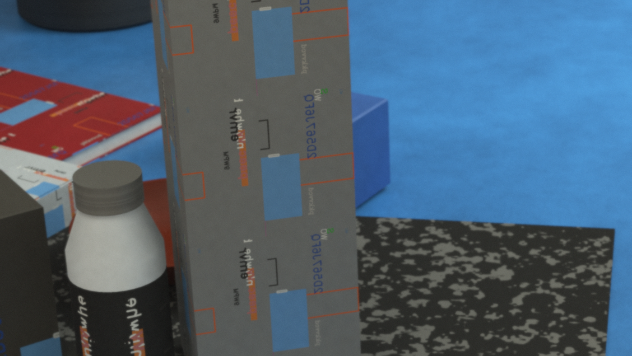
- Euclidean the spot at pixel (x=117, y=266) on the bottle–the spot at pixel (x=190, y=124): 7 cm.
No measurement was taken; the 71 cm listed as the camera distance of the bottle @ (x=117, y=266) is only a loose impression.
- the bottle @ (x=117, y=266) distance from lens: 69 cm.
